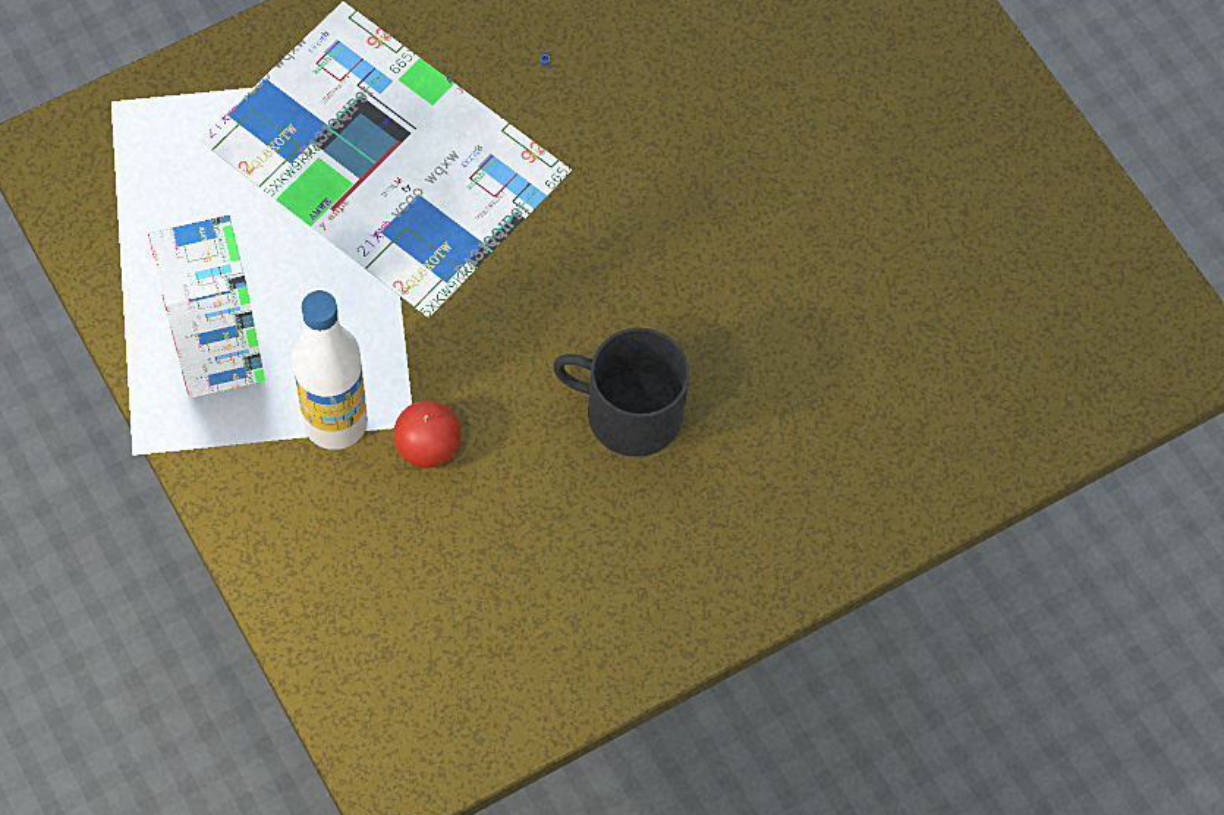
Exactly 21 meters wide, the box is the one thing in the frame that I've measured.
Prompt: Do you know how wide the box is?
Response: Roughly 0.07 meters. The 21 meters figure must have the wrong number or unit.

